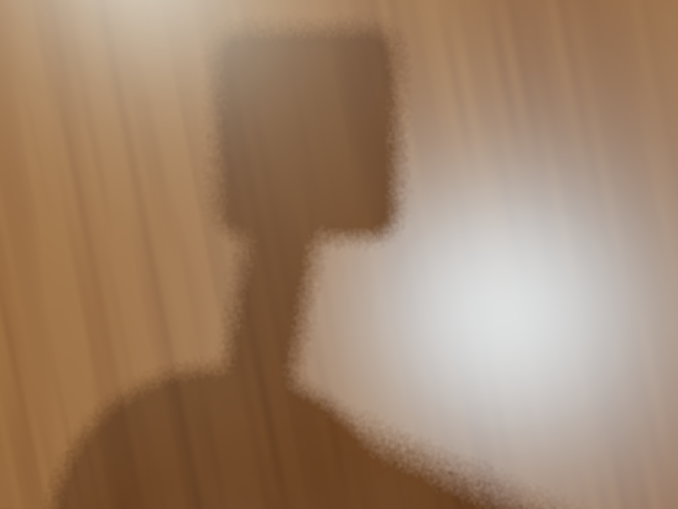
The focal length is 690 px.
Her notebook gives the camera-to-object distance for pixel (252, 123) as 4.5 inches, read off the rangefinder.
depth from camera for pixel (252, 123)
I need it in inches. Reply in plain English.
The depth of pixel (252, 123) is 4.5 inches.
